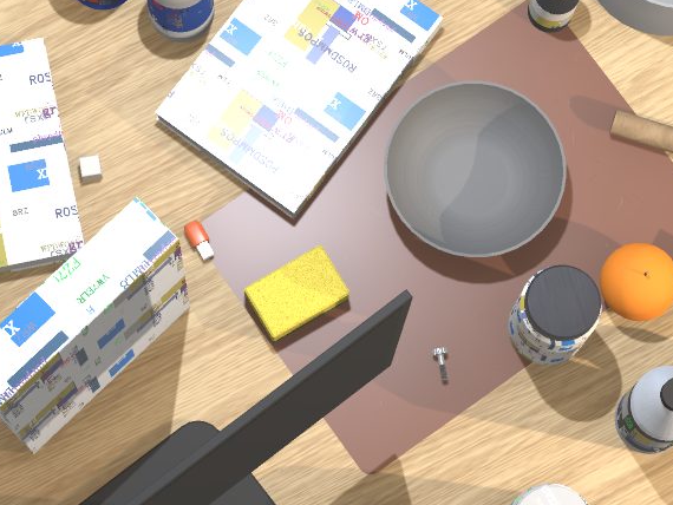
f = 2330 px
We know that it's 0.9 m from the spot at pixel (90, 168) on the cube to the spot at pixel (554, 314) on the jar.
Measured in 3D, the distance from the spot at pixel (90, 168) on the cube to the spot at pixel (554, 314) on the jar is 0.9 m.
